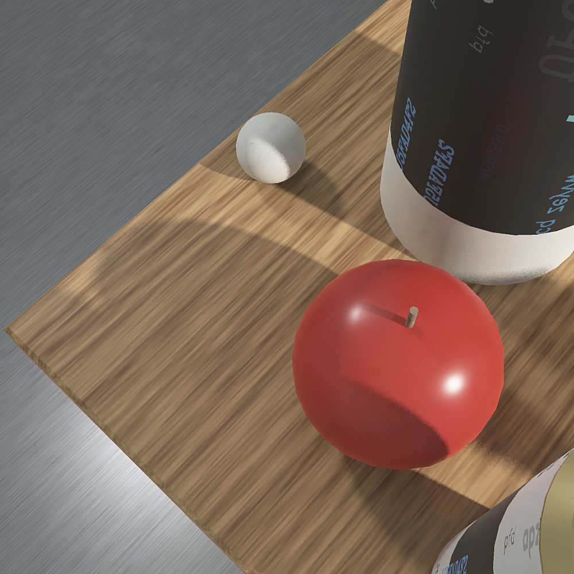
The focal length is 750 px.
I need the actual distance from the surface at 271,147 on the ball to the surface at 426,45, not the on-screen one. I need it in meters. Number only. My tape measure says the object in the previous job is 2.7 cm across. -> 0.092
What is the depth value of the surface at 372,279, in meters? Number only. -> 0.233
